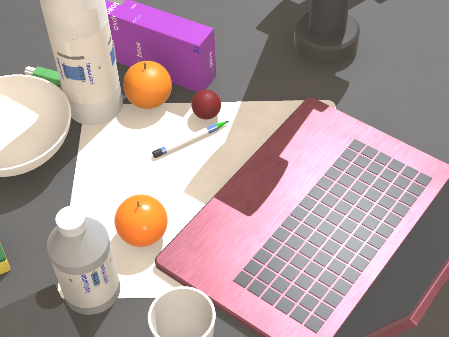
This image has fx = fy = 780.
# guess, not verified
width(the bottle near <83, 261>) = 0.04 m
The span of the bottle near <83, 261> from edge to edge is 0.06 m.
